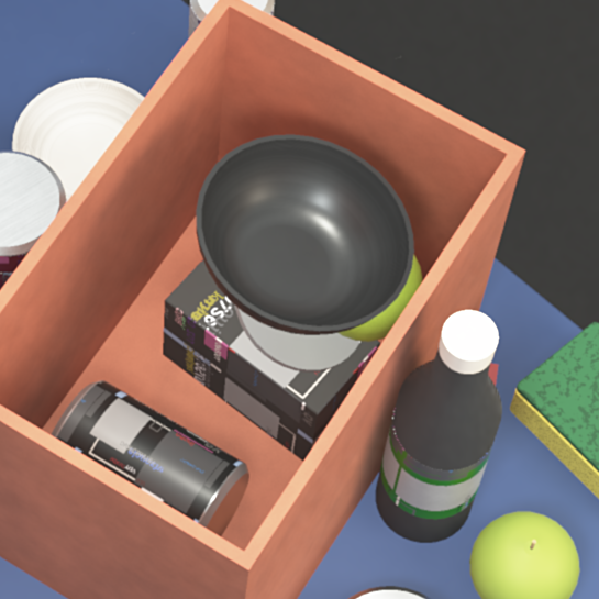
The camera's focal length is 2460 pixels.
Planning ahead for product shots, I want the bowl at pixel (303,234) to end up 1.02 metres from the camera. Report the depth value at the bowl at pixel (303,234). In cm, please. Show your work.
True size ≈ 12.5 cm
Opposite edges: (197, 235), (412, 235)
Size in pixels = 412 - 197 = 215 px
Depth = focal length · true size / size in pixels = 2460 · 12.5 / 215 = 143.0 cm
